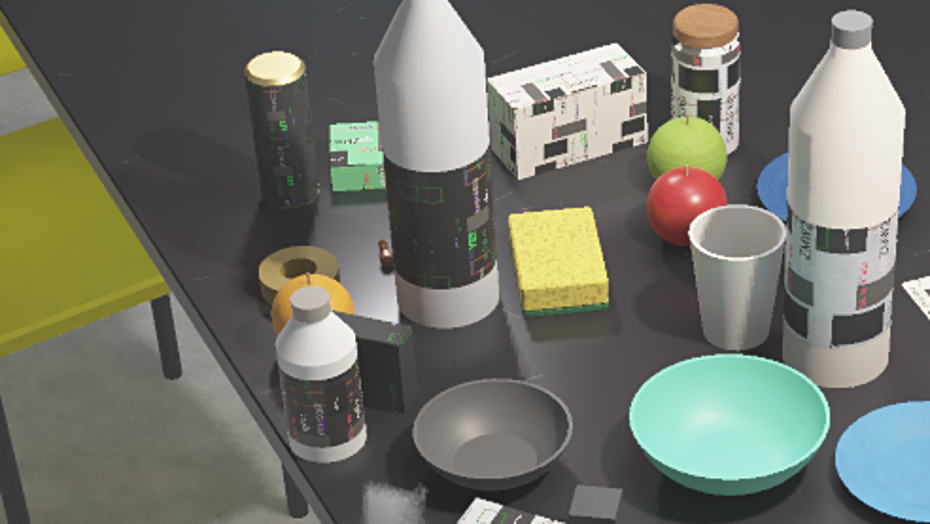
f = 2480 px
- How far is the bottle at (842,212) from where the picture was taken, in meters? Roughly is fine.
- Roughly 1.9 meters.
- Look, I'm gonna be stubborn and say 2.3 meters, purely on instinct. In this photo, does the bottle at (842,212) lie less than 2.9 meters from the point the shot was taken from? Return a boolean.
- True
